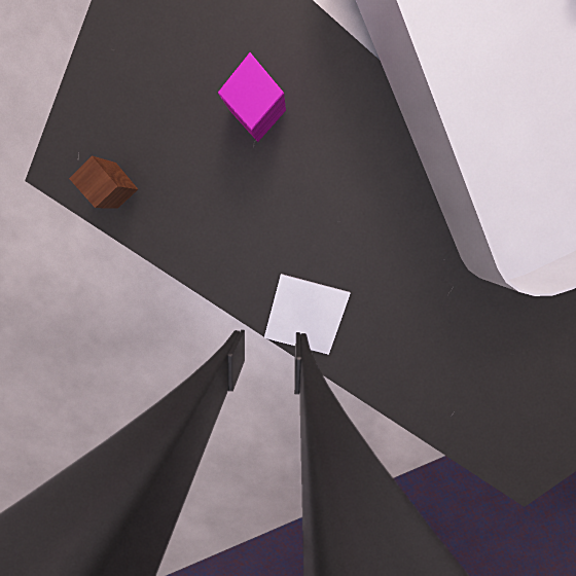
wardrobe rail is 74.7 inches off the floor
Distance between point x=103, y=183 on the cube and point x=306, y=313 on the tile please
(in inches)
7.5 inches

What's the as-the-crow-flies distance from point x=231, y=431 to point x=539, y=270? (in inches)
13.2 inches

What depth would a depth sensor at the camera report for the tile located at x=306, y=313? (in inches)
9.4 inches

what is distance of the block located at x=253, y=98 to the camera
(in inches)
6.6 inches

